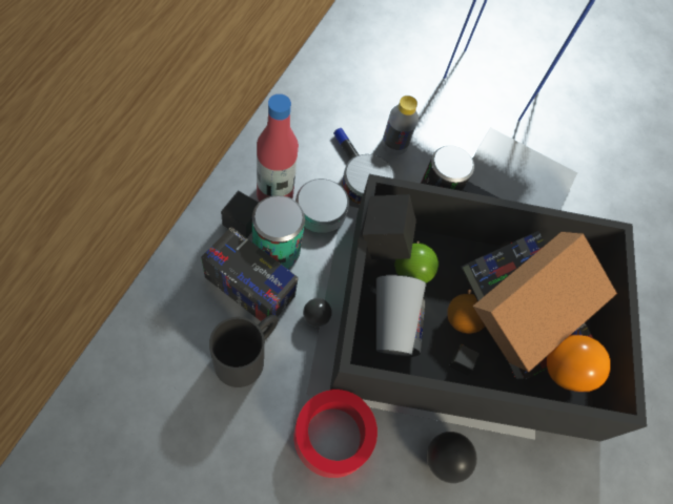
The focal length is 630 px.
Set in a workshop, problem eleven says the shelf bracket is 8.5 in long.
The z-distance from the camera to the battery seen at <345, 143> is 41.8 in.
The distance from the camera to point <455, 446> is 32.1 in.
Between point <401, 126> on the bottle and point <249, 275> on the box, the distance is 14 in.
